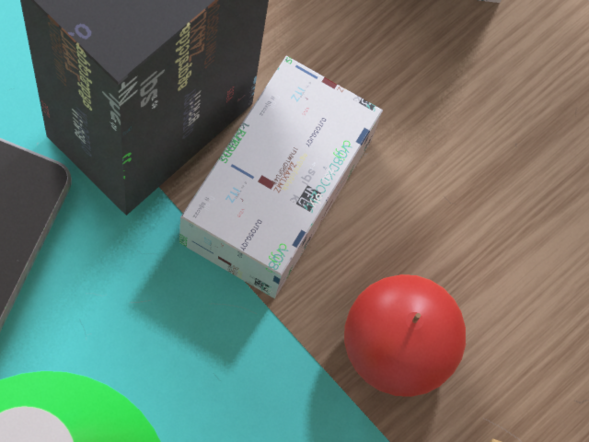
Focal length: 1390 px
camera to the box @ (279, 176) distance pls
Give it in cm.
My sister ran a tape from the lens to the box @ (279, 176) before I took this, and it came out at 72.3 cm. 72.3
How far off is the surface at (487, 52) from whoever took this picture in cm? 80.7
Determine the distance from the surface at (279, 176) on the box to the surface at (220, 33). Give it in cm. 10.2
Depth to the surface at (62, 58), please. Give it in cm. 63.1
